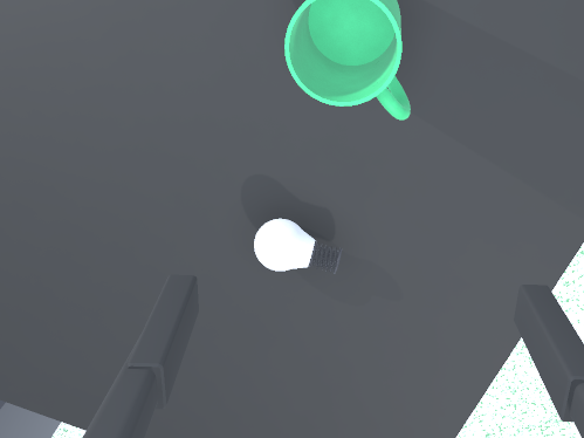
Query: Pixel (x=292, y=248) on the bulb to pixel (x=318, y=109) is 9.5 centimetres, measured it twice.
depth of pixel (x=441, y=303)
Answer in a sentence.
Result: That's 47.2 centimetres.
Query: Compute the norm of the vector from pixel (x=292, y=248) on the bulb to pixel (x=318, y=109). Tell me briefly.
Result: 9.5 centimetres
